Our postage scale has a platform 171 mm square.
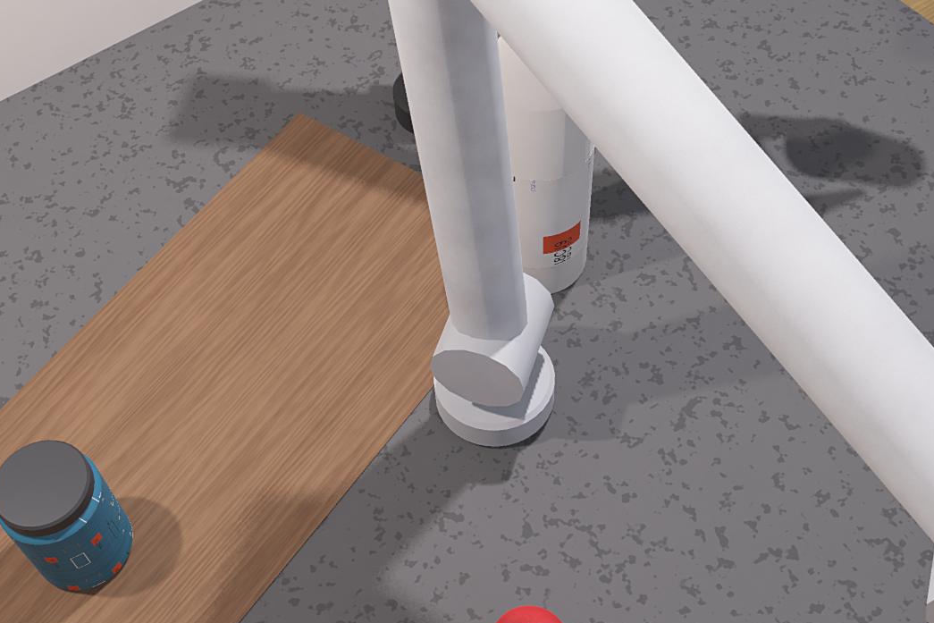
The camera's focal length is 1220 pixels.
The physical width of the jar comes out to 77 mm.
